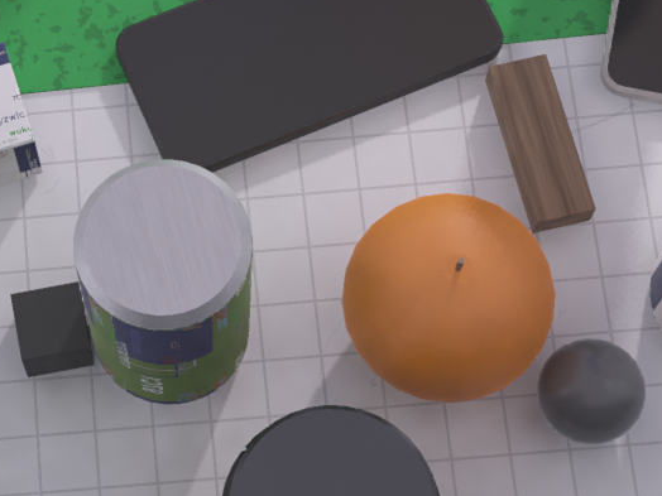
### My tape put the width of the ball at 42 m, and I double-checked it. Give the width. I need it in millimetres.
That 42 m doesn't fit this picture. I'd estimate 42 millimetres.

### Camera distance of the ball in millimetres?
About 780 millimetres.

